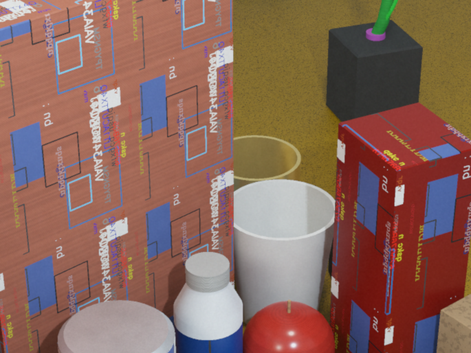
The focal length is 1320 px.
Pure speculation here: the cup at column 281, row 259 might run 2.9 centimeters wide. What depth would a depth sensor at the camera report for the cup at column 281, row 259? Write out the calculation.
Physical size ≈ 7.2 cm
Edges: (234, 251), (329, 251)
Apparent size = 329 − 234 = 95 px
Distance from the camera = focal length × physical size ÷ apparent size = 1320 × 7.2 ÷ 95 = 100.0 cm
